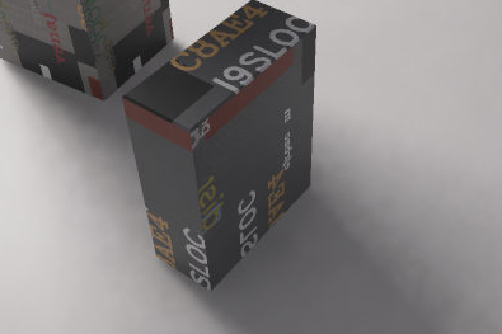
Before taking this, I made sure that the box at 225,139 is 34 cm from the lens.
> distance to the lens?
34 cm
